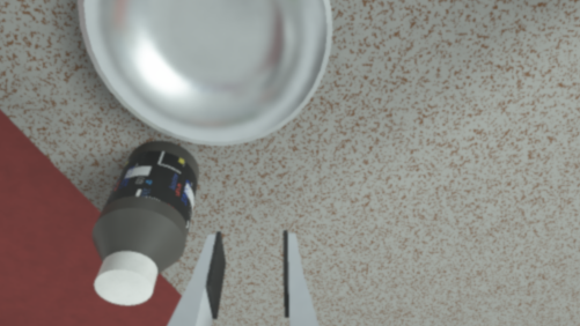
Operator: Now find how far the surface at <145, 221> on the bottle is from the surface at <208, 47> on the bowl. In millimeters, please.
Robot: 116 millimetres or so.
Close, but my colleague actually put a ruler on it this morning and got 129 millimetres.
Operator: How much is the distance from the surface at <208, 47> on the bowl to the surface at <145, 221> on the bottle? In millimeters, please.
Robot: I get 129 millimetres.
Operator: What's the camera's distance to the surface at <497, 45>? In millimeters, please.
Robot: The depth is 290 millimetres.
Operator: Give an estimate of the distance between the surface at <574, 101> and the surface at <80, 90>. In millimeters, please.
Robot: It comes to 409 millimetres.
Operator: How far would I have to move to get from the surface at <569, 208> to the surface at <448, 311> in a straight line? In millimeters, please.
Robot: 196 millimetres
